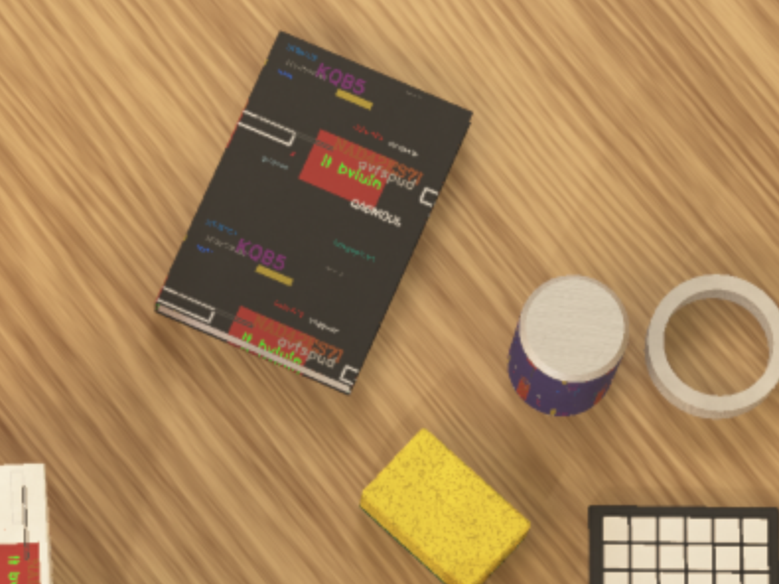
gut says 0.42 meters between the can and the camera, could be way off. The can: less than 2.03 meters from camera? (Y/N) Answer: N
